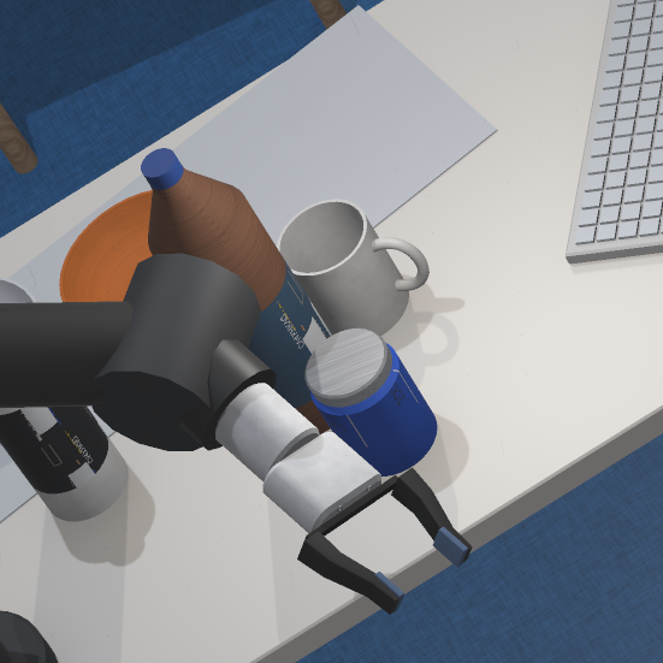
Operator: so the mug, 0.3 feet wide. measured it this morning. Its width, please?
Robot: 0.3 feet
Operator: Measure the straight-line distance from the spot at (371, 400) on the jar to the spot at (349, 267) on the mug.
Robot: 0.6 feet
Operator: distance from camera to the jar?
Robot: 13.4 feet
